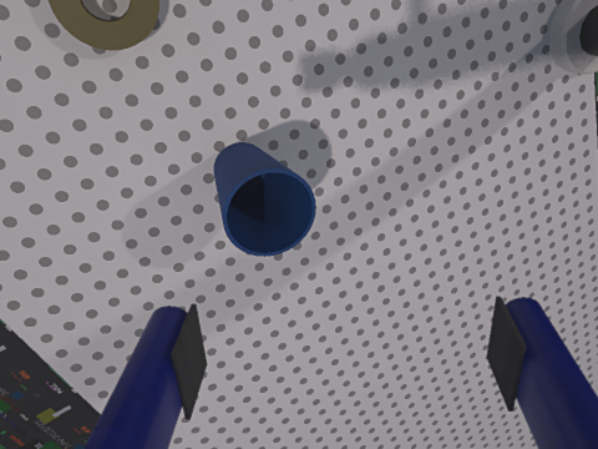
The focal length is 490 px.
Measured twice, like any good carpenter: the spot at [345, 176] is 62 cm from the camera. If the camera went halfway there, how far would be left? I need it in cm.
31 cm
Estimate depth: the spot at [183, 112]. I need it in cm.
52.7 cm
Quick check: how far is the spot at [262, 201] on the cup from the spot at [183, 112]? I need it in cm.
12.4 cm
